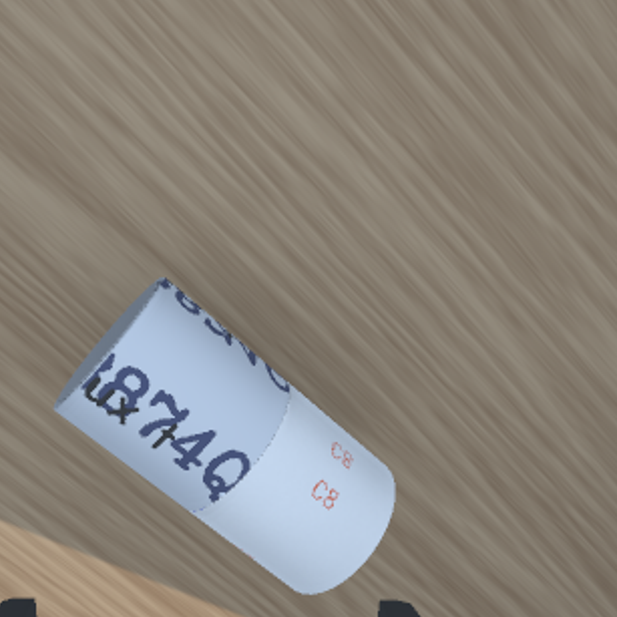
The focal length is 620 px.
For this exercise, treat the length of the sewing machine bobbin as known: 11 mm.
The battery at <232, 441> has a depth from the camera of 85 mm.
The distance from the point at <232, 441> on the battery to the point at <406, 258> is 45 mm.
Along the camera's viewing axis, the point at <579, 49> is 105 mm out.
